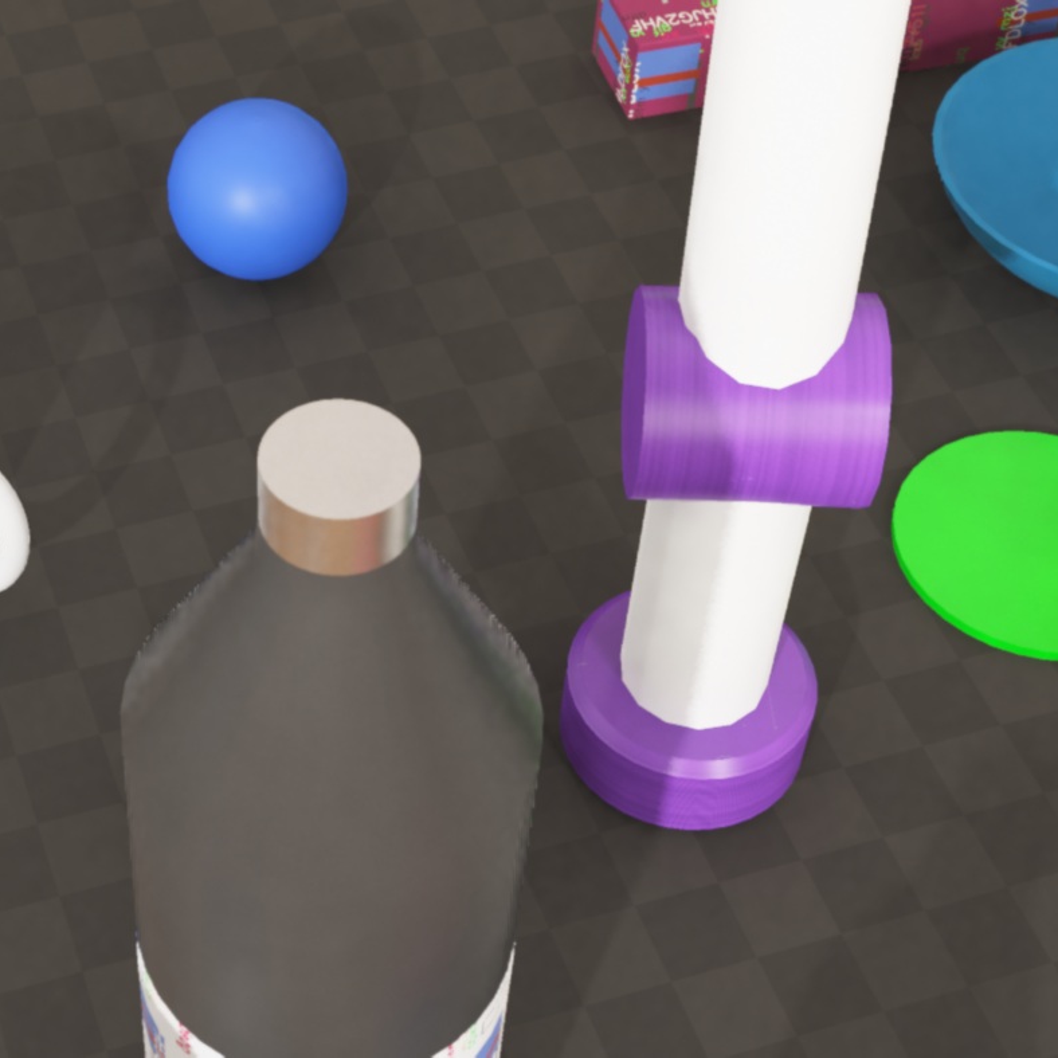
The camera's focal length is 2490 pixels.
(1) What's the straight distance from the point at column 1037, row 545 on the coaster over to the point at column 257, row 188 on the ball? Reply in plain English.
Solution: Straight line: 29.7 cm.
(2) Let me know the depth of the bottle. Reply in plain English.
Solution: I'd estimate 48 cm.
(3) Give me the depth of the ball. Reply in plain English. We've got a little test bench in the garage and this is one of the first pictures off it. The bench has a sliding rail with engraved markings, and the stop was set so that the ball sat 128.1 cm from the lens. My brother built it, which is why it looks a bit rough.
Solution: 128.1 cm from the camera.
